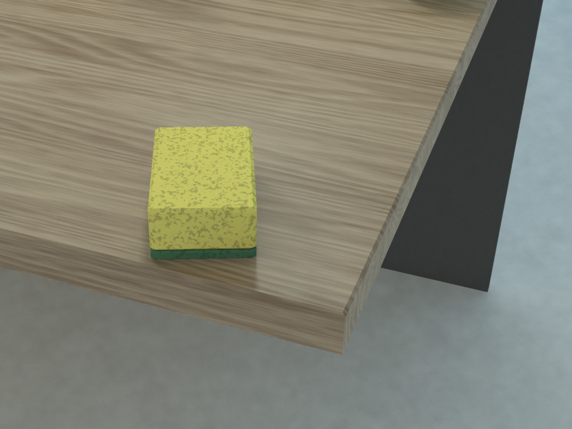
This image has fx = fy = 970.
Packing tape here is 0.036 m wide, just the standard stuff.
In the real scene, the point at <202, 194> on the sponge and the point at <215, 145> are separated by 0.052 m, point to point.
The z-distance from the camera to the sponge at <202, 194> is 0.535 m.
